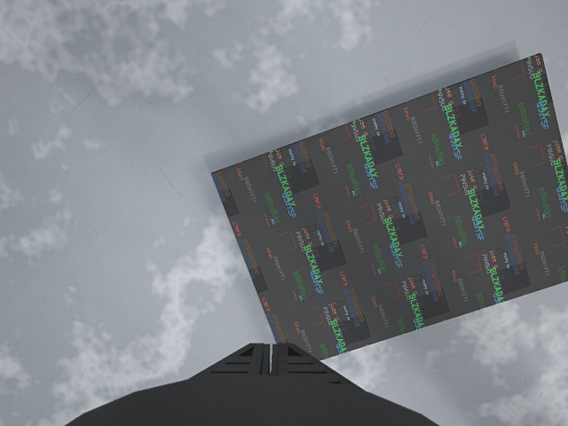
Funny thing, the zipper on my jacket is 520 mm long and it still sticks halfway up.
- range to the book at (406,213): 222 mm
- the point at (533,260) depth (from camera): 226 mm
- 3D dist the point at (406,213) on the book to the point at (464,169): 49 mm
